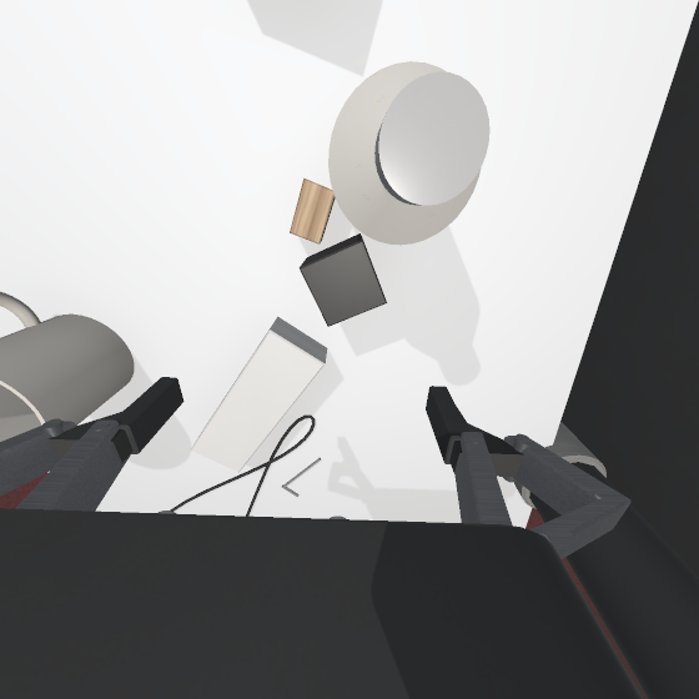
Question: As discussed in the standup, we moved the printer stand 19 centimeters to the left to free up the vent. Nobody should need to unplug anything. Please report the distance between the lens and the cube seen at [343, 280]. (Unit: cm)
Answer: About 19.4 centimeters.

